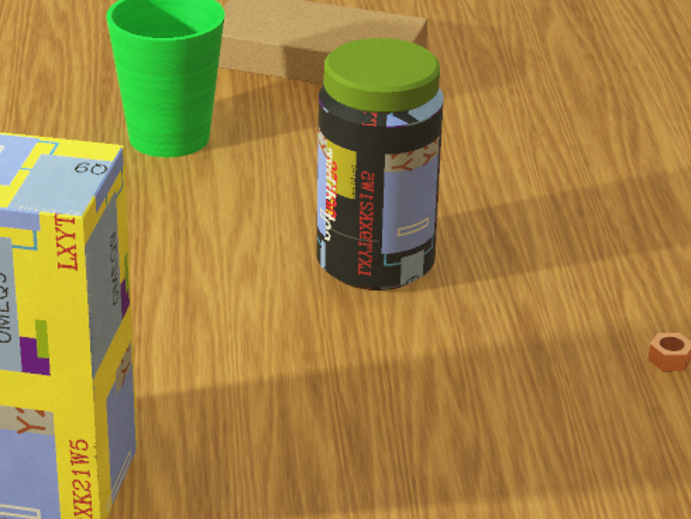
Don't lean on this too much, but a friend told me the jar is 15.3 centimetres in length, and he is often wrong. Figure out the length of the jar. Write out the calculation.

Distance ≈ 100.5 cm
Edges: (375, 290), (383, 39)
Span in pixels = √((383 − 375)² + (290 − 39)²) = 251 px
Focal length ≈ 1920 px
True span = distance × span in pixels ÷ focal length = 100.5 × 251 ÷ 1920 = 13.1 cm
